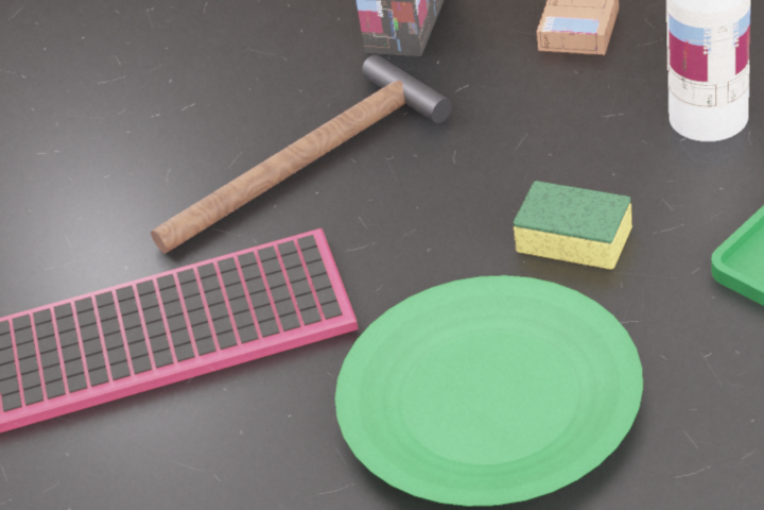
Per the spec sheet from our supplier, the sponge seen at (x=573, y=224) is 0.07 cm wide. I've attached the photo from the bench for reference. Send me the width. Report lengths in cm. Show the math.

0.07 cm can't be right, so I'll go by the picture.
Distance from the camera ≈ 154.2 cm
Edges: (566, 260), (578, 188)
Size in pixels = √((578 - 566)² + (260 - 188)²) = 73 px
Focal length ≈ 1710 px
Actual size = distance from the camera × size in pixels / focal length = 154.2 × 73 / 1710 = 6.6 cm
